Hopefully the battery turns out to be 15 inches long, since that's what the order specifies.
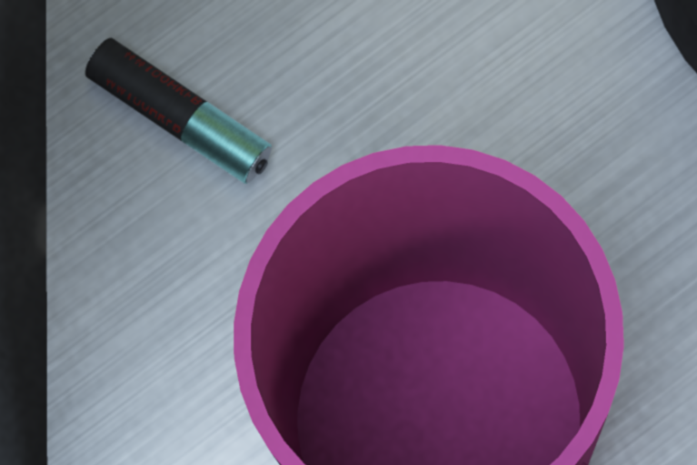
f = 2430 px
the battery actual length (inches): 2
